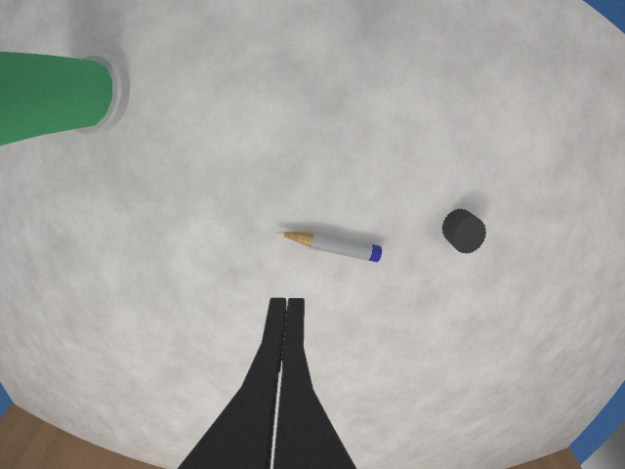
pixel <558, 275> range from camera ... 34.8 cm
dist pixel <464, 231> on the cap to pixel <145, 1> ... 40.8 cm
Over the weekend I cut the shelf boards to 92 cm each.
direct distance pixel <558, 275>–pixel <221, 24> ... 52.3 cm
